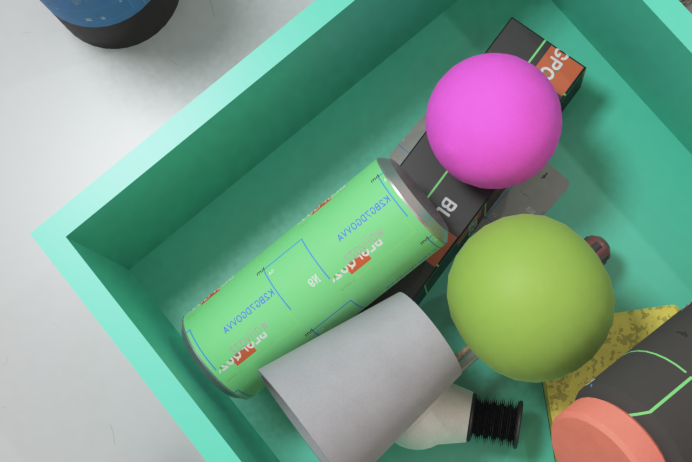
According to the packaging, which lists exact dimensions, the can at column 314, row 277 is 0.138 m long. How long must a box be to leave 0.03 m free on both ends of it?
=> 0.198 m
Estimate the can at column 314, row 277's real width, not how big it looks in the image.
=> roughly 0.051 m
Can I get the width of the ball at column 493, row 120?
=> roughly 0.065 m
